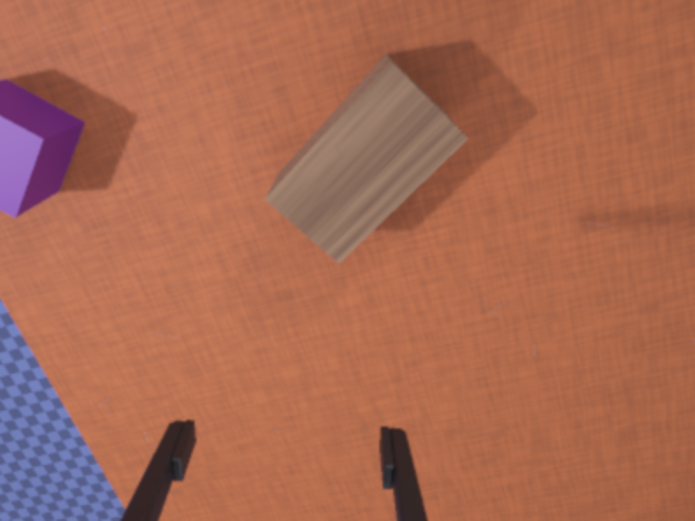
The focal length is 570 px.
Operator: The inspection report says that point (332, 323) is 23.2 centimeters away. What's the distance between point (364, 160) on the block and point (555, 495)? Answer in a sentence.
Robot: Going straight from point (364, 160) on the block to point (555, 495) covers 18.7 centimeters.
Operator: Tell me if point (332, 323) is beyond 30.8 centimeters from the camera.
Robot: no
